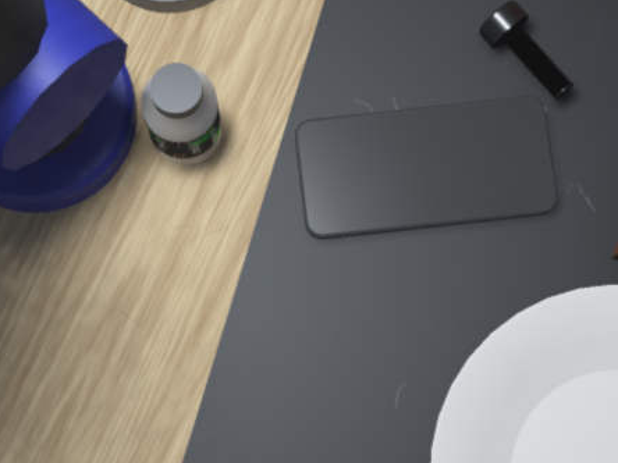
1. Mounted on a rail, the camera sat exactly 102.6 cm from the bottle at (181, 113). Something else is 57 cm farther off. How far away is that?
159.6 cm
